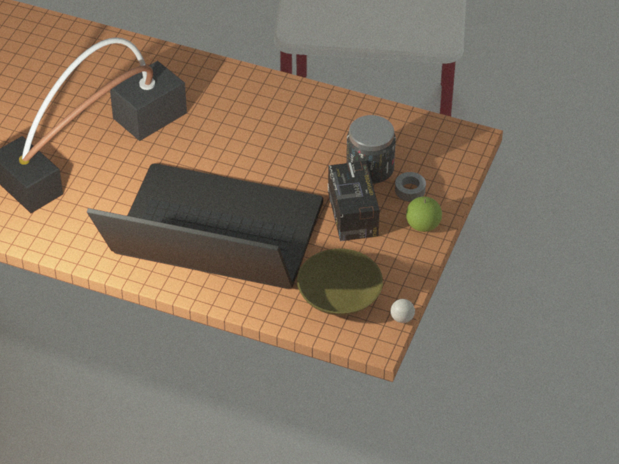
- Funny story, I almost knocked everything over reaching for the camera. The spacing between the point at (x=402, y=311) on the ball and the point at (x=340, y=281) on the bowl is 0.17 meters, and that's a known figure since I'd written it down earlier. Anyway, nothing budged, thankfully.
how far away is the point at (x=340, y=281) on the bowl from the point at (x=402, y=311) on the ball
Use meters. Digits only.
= 0.17
